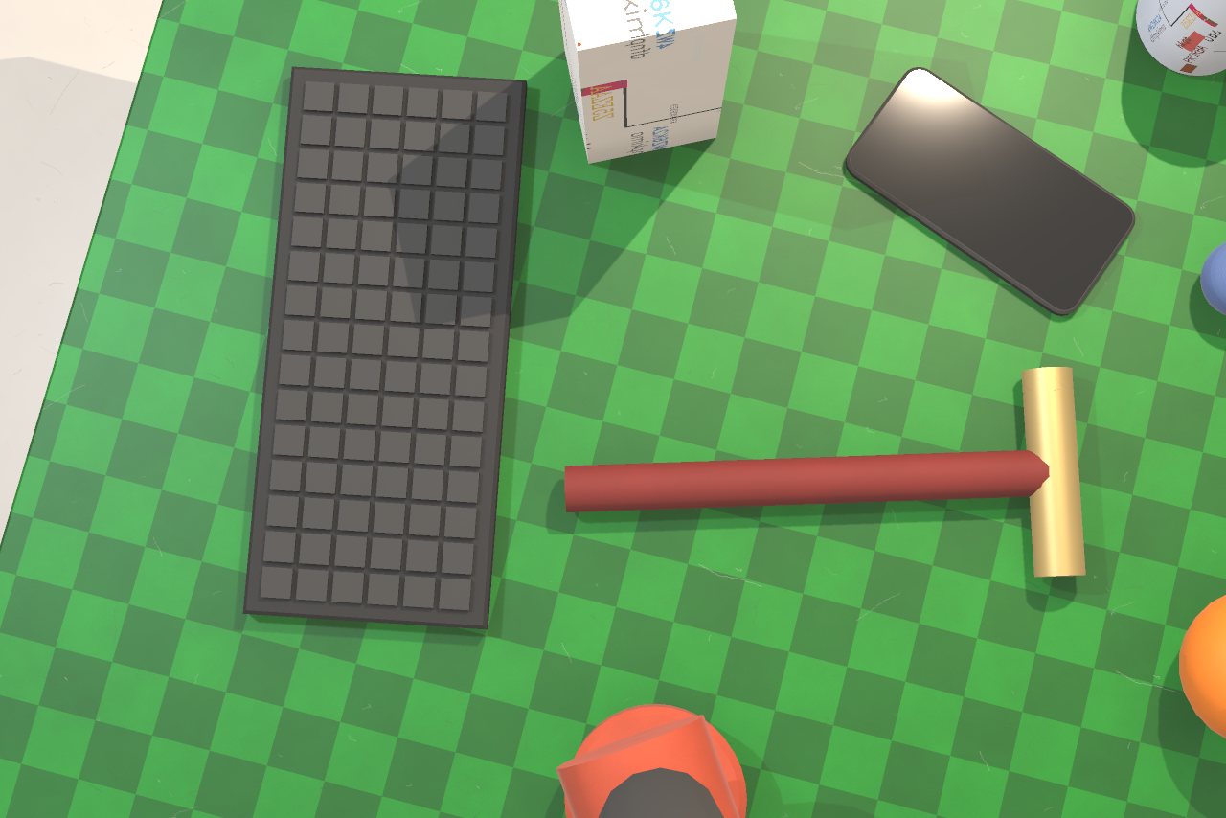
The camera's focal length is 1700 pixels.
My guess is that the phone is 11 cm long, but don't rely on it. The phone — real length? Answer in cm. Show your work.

Distance from the camera ≈ 93.1 cm
Endpoints: (876, 112), (1104, 268)
Size in pixels = √((1104 - 876)² + (268 - 112)²) = 276 px
True size = distance from the camera · size in pixels / focal length = 93.1 · 276 / 1700 = 15.1 cm
